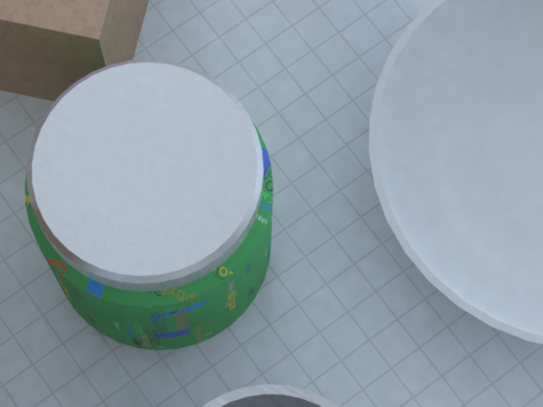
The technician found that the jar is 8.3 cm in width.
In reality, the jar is 8.3 cm wide.
